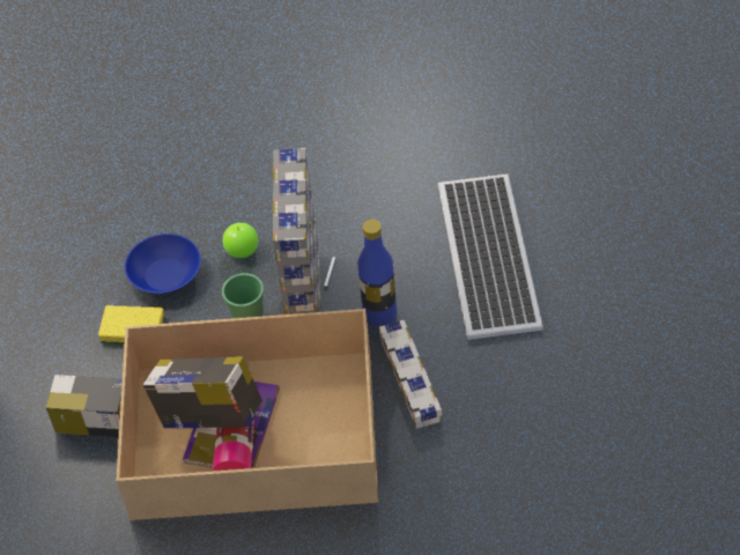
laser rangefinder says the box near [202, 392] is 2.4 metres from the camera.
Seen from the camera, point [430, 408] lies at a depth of 2.5 metres.
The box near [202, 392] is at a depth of 2.4 metres.
